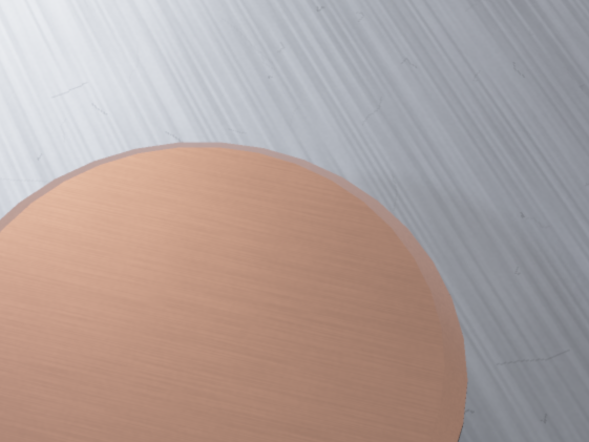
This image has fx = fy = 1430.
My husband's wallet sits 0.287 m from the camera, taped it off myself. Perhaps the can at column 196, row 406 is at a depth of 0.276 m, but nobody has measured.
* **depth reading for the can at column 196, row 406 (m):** 0.214
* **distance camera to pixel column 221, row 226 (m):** 0.232
